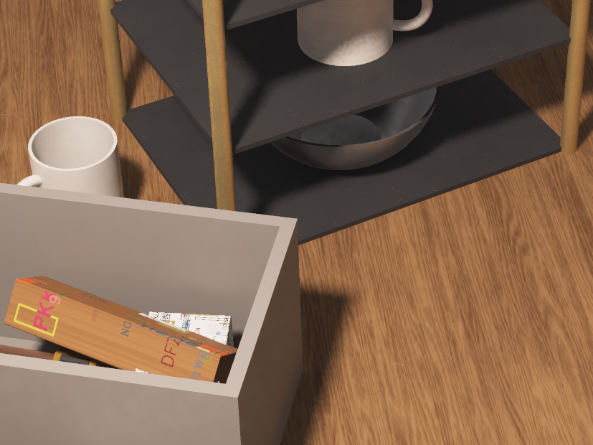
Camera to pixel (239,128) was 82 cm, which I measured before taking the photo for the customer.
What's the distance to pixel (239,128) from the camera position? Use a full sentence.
The camera depth at pixel (239,128) is 82 cm.
